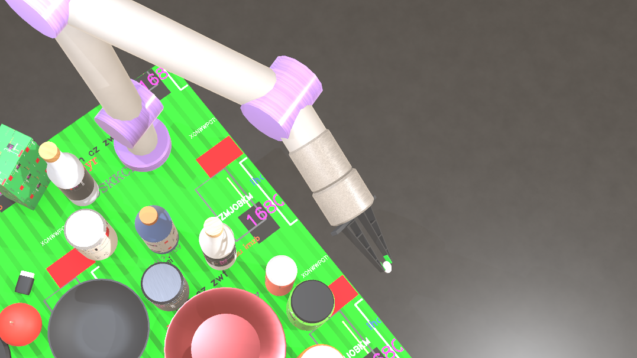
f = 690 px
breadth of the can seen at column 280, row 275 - 0.052 m
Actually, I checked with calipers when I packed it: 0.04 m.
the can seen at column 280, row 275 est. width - 0.04 m
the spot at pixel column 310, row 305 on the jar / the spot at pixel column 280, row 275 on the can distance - 0.054 m
